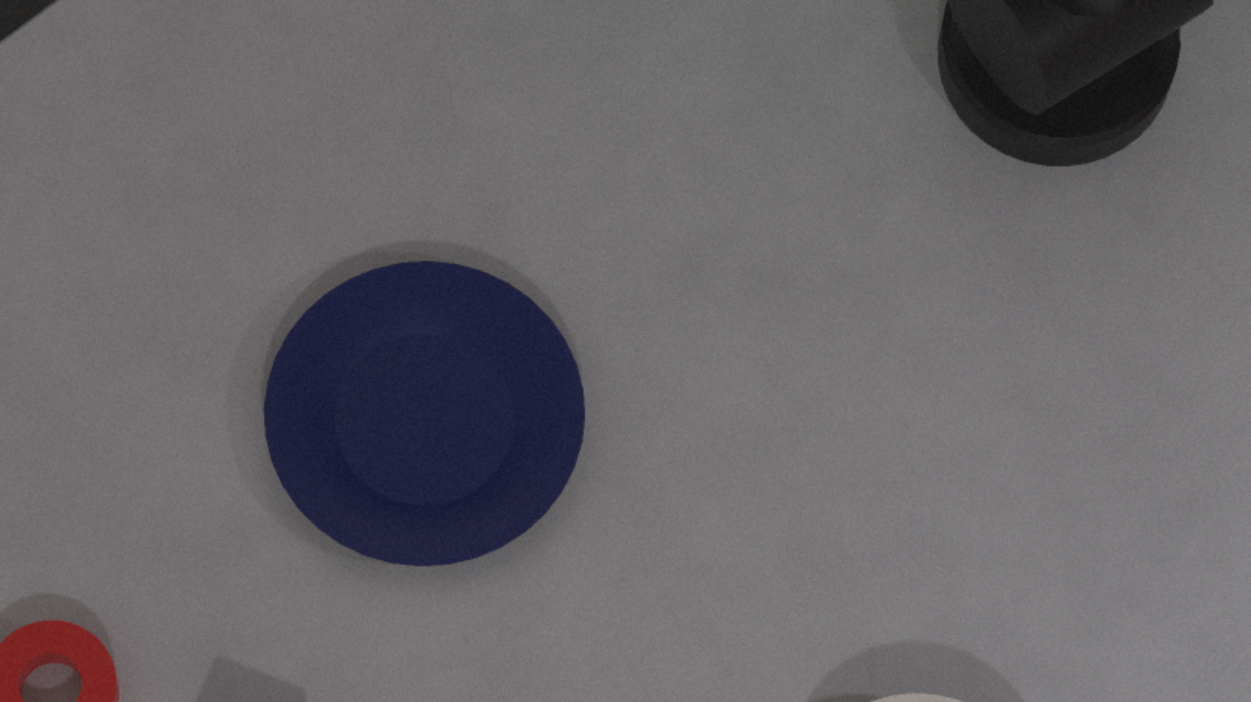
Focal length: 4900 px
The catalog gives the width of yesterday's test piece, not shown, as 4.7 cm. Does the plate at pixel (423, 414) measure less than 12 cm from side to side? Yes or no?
no
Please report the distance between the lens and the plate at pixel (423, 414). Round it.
Maybe 252 cm.
